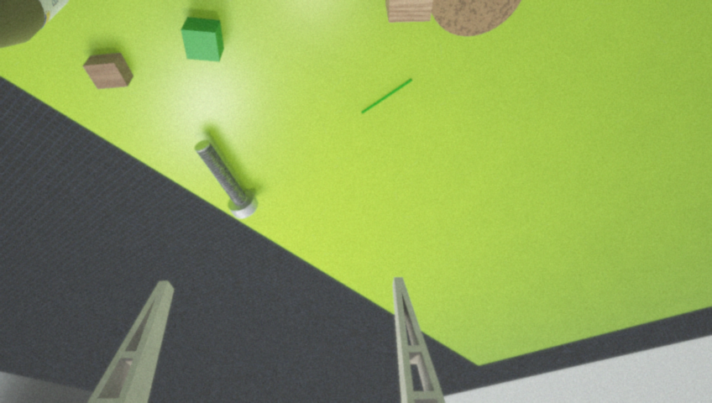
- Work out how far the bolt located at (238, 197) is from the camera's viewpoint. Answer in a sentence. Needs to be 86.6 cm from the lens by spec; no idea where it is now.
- I'd estimate 53.6 cm.
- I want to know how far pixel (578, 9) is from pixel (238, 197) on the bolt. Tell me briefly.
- ~43.4 cm
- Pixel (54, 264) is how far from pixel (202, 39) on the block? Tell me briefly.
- Around 254.2 cm.
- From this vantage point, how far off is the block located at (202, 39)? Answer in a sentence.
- The block located at (202, 39) sits about 37.2 cm away.
